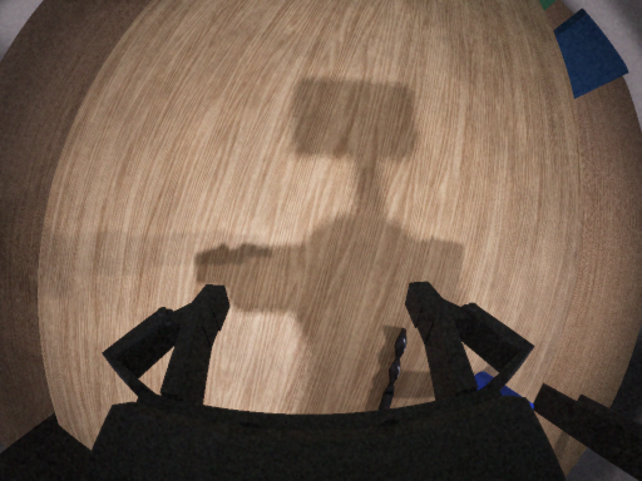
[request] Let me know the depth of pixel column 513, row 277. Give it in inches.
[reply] 7 inches.
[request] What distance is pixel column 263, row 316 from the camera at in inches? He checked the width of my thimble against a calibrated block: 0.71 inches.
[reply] 6.3 inches.
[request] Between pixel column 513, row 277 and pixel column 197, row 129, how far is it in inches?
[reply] 11.3 inches.
